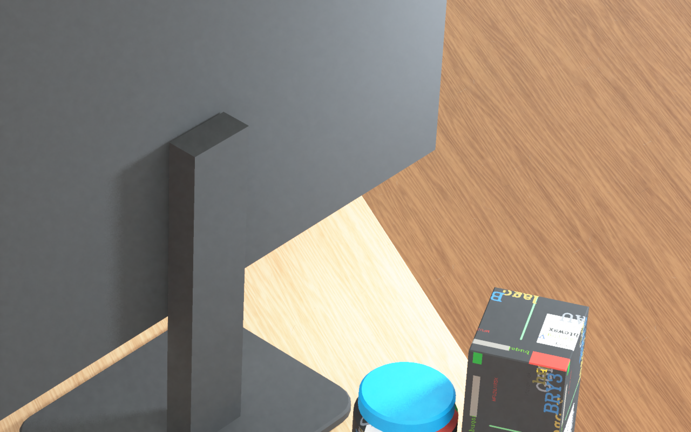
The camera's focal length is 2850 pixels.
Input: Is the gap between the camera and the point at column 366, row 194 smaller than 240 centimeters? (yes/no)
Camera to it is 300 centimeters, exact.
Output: No
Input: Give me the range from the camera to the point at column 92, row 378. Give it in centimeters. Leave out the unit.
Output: 169
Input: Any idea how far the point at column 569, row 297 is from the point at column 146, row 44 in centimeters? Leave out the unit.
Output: 144
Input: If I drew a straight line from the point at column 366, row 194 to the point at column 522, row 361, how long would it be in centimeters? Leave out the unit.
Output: 151
